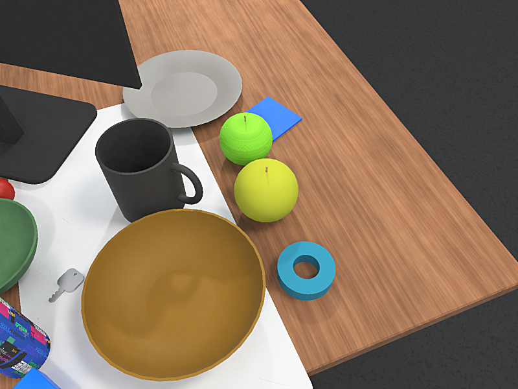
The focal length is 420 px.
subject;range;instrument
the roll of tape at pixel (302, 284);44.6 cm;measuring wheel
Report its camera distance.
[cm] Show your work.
Depth = 44.6 cm (from the question)
No estimate is needed, so the answer is 44.6 cm.
